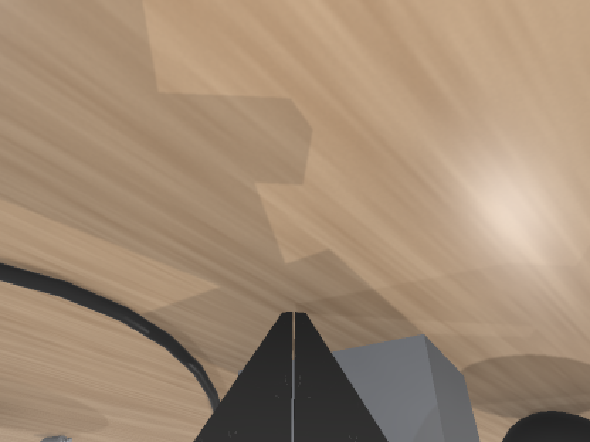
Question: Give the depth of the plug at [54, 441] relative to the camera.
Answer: 309 millimetres.

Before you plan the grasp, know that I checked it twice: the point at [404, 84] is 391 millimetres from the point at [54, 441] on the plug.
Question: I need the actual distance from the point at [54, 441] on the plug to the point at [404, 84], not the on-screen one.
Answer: 391 millimetres.

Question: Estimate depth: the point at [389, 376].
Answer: 127 millimetres.

